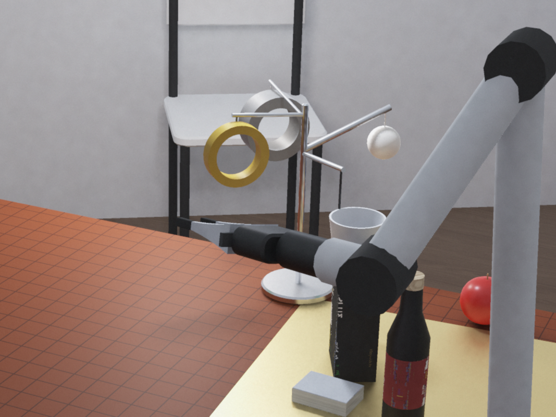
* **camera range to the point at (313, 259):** 4.5 ft.
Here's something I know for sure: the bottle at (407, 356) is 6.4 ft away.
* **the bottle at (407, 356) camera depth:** 6.4 ft.
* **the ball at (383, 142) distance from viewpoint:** 7.9 ft.
